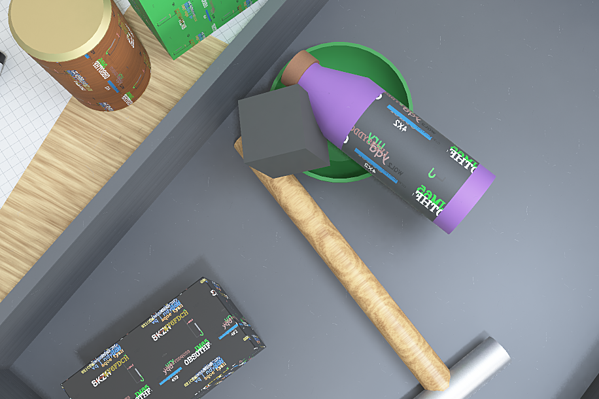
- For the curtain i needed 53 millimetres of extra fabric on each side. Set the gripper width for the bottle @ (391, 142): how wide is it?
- 53 millimetres
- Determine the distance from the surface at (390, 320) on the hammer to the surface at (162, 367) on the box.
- 176 millimetres
